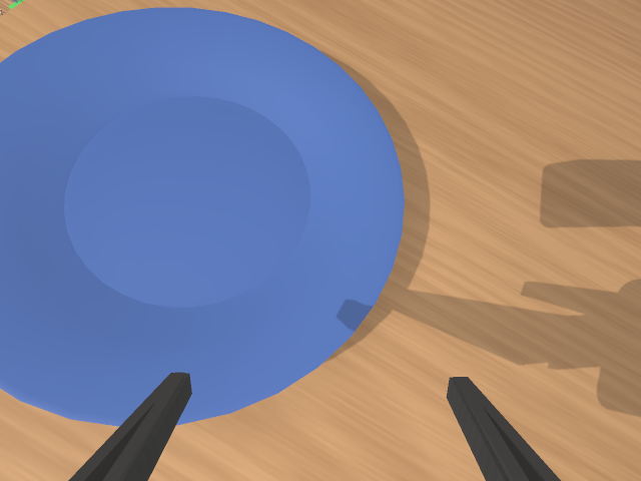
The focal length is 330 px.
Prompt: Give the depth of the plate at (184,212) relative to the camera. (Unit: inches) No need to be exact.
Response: It's roughly 6 in from the lens.

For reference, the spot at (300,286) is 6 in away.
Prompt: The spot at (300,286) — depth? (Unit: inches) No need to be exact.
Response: 6 in from the camera.

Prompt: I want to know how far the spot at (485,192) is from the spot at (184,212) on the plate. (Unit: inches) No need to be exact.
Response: 7 in

